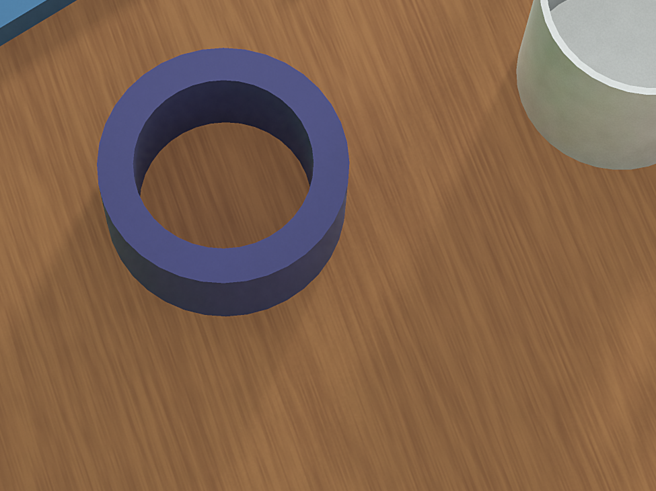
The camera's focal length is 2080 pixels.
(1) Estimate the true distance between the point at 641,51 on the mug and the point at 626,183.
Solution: Roughly 64 mm.
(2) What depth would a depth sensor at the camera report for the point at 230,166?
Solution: Roughly 928 mm.
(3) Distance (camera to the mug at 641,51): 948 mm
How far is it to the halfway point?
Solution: 474 mm.
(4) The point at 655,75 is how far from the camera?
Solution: Roughly 944 mm.
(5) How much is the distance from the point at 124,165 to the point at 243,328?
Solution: Roughly 90 mm.
